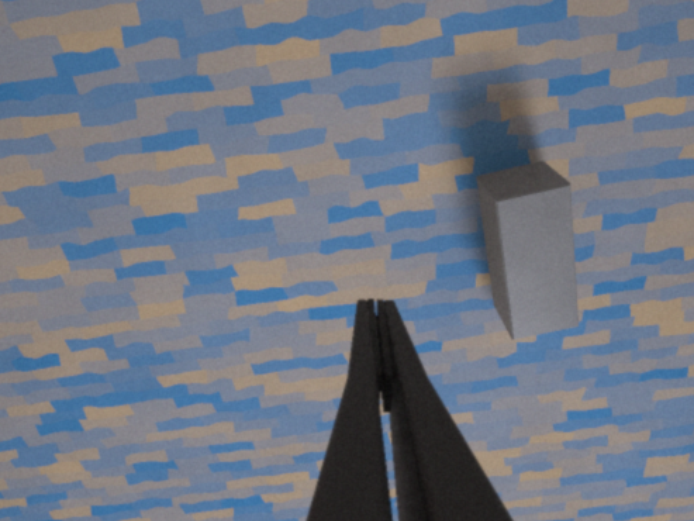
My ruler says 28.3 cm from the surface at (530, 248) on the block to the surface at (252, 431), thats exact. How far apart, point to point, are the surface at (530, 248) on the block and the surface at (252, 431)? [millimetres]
283 mm

